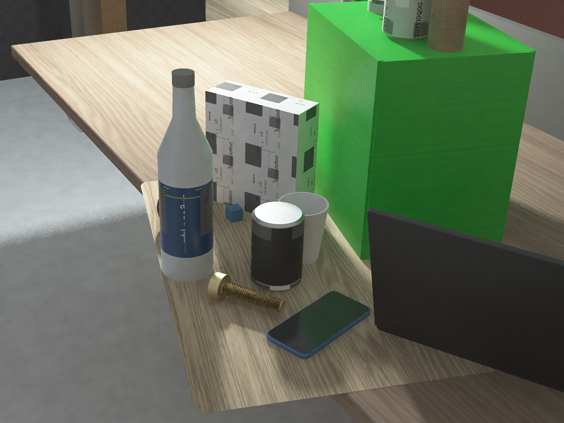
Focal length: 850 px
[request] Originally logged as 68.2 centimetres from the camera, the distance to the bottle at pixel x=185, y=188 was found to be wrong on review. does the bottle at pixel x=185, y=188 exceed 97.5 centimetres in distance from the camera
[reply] Yes
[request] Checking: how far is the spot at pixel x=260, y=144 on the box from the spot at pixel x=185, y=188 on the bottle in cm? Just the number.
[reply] 22.7
